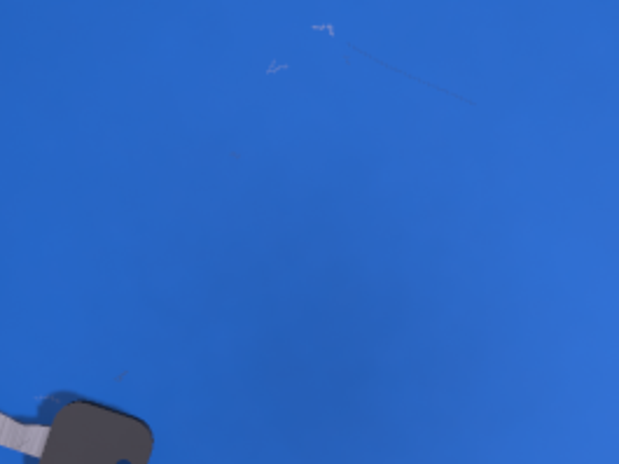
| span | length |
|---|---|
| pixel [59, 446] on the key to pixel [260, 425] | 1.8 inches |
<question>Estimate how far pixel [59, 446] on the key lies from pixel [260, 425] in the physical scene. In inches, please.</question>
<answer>1.8 inches.</answer>
